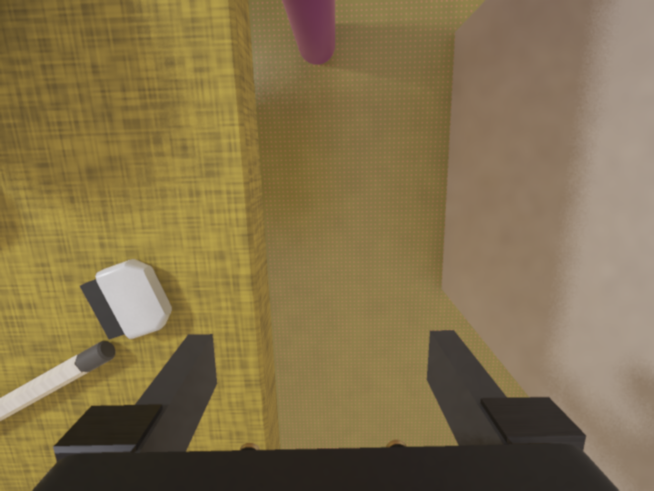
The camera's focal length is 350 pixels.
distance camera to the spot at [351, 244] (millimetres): 971
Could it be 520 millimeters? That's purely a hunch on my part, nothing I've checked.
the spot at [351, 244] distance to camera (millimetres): 971
